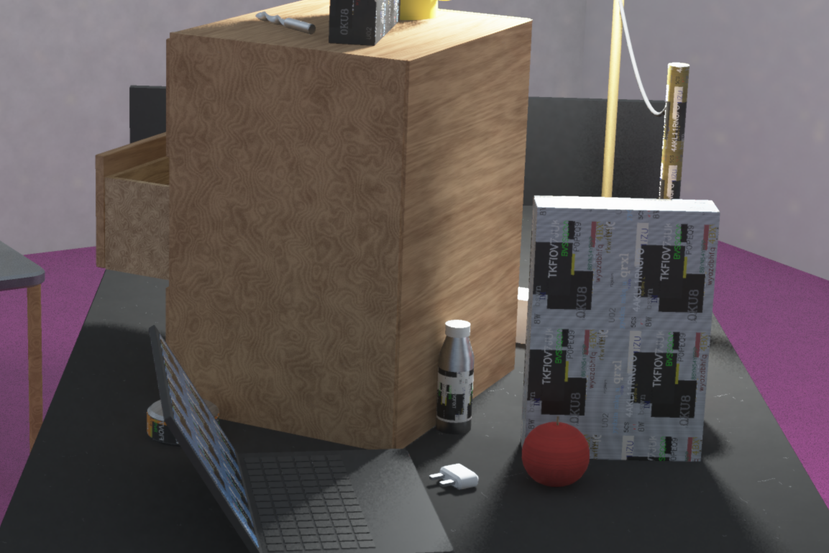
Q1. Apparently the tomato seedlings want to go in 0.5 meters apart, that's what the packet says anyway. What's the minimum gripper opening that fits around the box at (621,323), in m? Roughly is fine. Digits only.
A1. 0.2

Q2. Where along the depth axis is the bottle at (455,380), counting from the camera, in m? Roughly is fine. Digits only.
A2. 2.5

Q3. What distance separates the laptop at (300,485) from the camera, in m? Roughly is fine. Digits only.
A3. 2.3

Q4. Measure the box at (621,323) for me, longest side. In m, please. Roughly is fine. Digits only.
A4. 0.3

